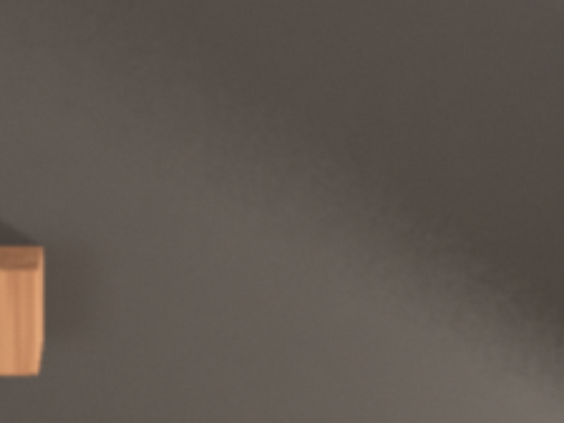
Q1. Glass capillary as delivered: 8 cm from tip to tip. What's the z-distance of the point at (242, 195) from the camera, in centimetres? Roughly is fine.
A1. 22 cm.

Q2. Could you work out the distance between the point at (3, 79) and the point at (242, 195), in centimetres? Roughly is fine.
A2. 6 cm.

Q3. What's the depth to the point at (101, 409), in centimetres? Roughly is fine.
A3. 22 cm.

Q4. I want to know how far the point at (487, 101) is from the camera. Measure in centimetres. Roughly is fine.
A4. 23 cm.

